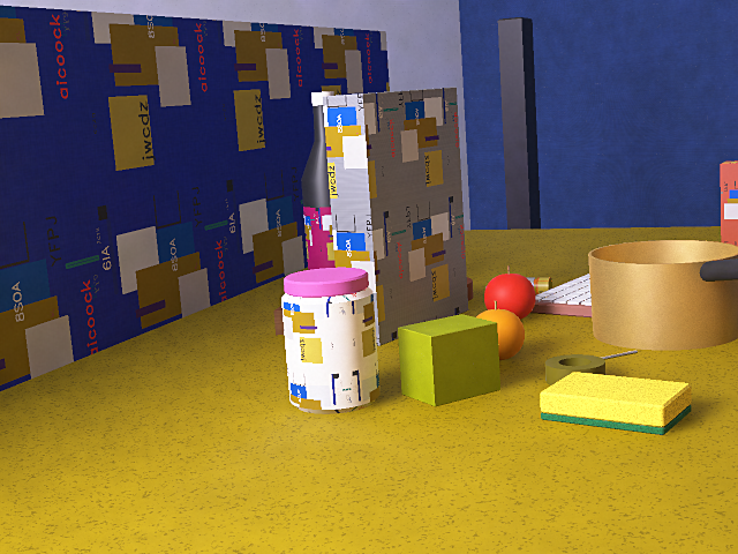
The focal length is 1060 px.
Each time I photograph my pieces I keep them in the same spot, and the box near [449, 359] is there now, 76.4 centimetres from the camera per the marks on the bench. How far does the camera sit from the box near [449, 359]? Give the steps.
Depth: about 76.4 cm (given)
So the depth is 76.4 cm.
